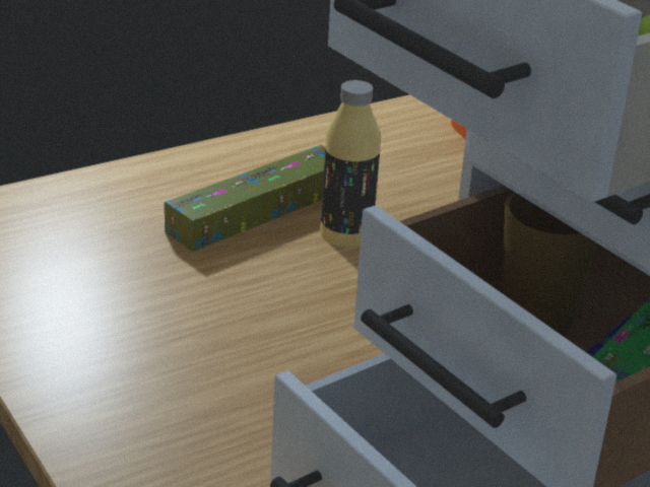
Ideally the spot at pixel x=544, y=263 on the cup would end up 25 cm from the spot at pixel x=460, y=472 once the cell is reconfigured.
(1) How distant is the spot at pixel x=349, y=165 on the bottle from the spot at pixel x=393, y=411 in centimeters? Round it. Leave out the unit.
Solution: 31
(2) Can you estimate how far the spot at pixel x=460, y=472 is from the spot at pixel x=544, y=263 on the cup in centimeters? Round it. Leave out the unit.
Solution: 20
